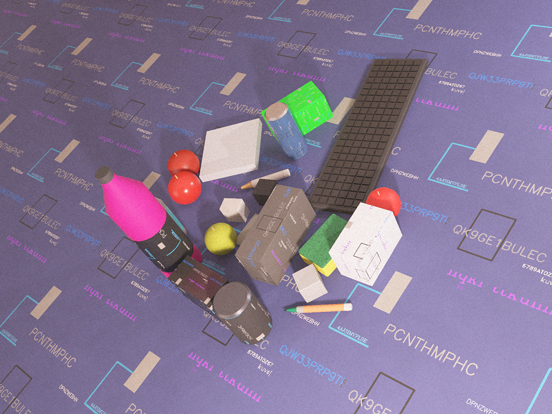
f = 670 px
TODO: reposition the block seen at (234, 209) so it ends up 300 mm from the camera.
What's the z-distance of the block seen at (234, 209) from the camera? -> Its depth is about 1395 mm.
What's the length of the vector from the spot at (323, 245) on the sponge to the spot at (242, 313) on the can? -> Straight line: 213 mm.
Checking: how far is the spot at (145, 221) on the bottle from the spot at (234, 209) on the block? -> I get 216 mm.
